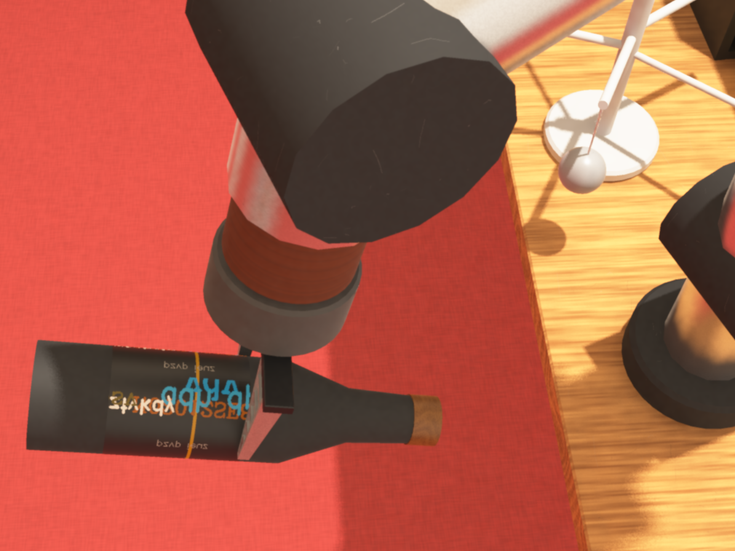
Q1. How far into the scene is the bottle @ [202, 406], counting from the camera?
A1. 0.589m

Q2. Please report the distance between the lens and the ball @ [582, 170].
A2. 0.892m

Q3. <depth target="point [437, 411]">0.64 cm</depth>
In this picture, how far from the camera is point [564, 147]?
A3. 1.026m

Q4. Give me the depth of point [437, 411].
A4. I think there's been a mix-up: it looks like 0.64m, not 0.64 cm.

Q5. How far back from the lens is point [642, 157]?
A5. 1.023m

